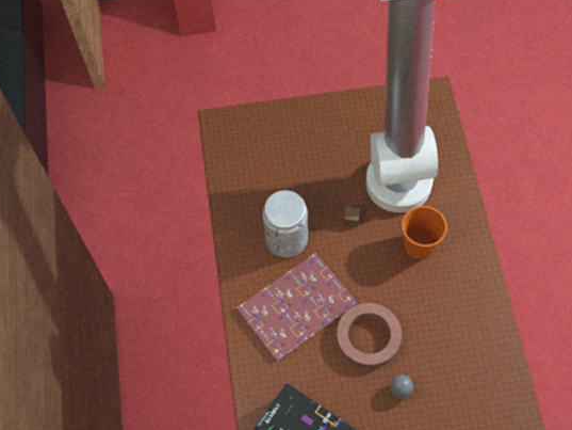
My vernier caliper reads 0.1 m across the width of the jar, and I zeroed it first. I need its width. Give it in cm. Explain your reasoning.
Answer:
Actual size = 10.0 cm (from the question)
Answer: 10.0 cm
